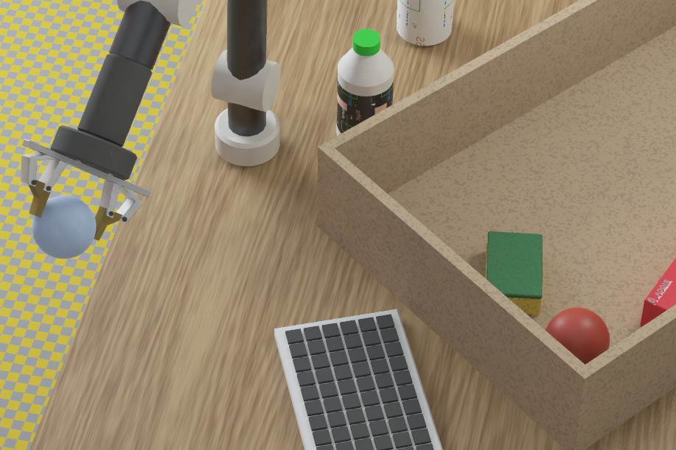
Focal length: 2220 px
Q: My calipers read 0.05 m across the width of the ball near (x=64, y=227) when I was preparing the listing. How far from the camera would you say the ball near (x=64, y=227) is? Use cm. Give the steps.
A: Actual size ~ 5.0 cm (given)
Opposite edges: (43, 209), (88, 248)
Size in the image = sqrt((88 - 43)**2 + (248 - 209)**2) = 60 px
Distance = focal length * actual size / size in the image = 2220 * 5.0 / 60 = 185.0 cm
